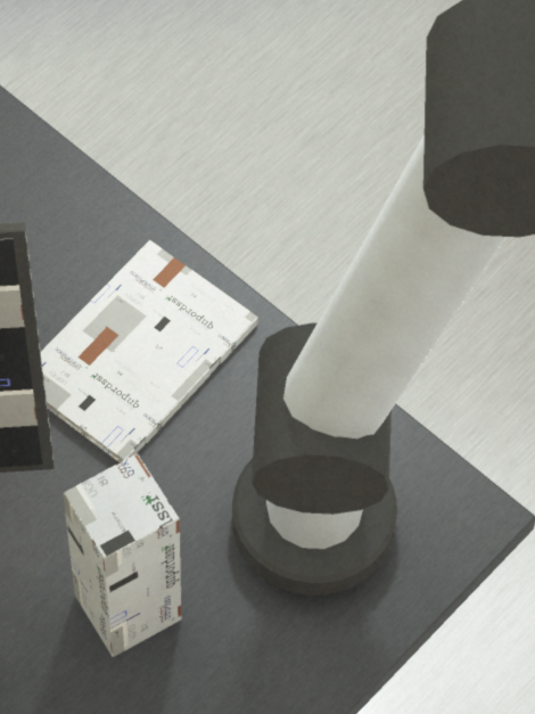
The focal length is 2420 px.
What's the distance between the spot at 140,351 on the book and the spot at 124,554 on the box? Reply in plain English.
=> My estimate is 0.34 metres.
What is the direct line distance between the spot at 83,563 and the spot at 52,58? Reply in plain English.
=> Close to 1.55 metres.
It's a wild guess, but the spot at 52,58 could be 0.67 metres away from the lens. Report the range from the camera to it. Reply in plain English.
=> Somewhere near 3.39 metres.
